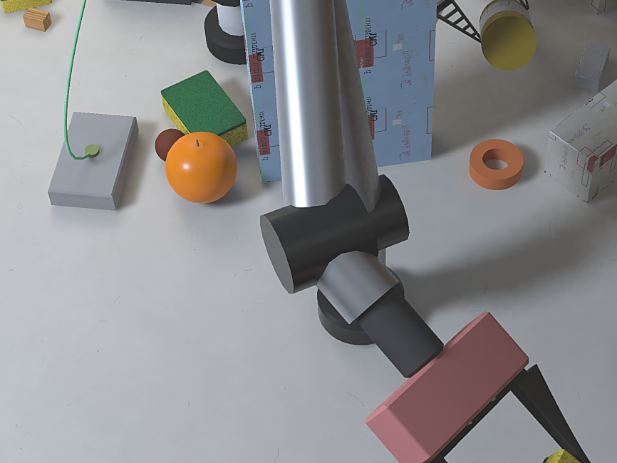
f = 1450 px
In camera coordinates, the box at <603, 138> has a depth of 159 cm.
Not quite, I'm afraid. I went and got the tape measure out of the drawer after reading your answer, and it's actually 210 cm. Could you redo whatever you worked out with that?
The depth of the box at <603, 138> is 210 cm.
